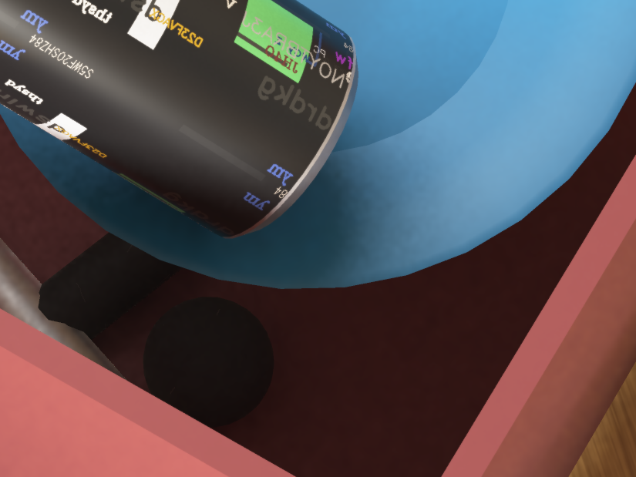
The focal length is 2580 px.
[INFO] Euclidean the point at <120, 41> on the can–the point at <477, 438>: 137 millimeters
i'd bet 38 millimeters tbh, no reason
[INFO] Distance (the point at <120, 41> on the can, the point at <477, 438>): 137 millimeters
